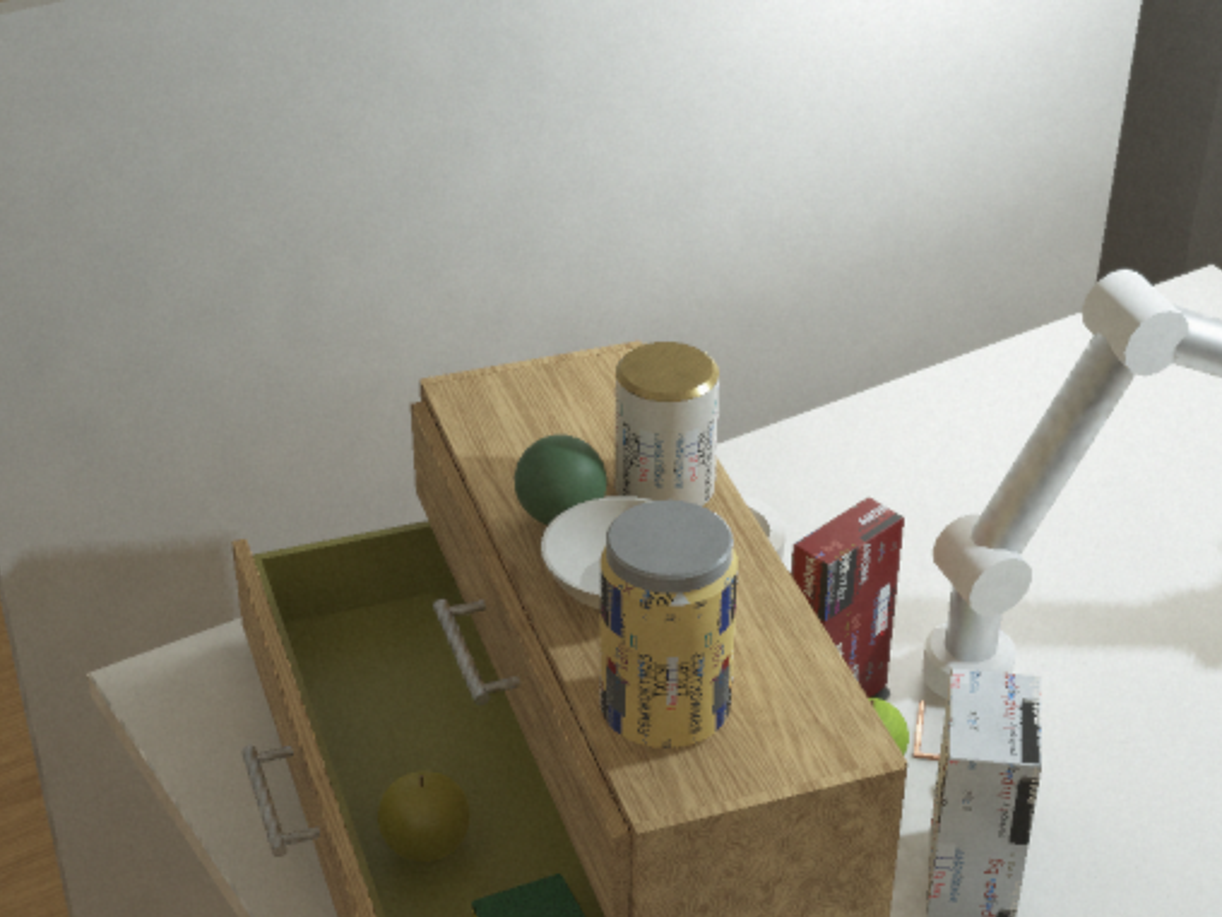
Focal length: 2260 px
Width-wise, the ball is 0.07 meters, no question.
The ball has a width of 0.07 meters.
